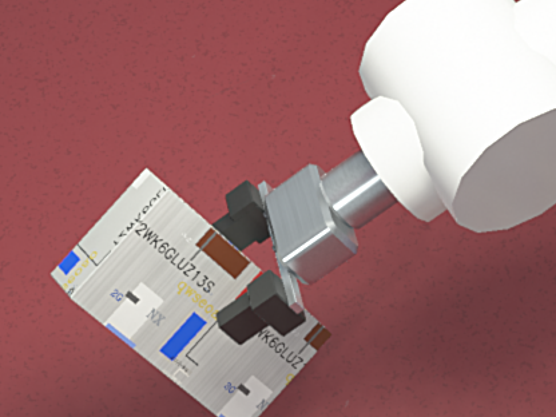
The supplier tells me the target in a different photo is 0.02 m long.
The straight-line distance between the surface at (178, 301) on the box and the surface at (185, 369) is 0.05 m.
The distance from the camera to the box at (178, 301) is 1.35 m.
